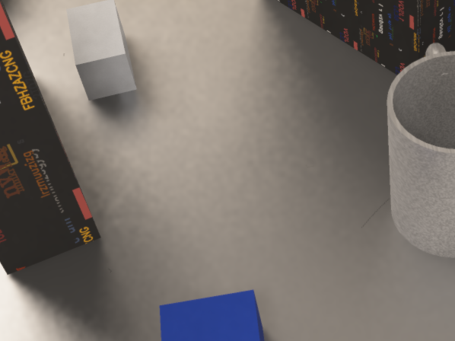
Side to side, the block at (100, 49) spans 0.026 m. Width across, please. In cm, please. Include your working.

Real size ≈ 2.6 cm (from the question)
No estimate is needed, so the answer is 2.6 cm.
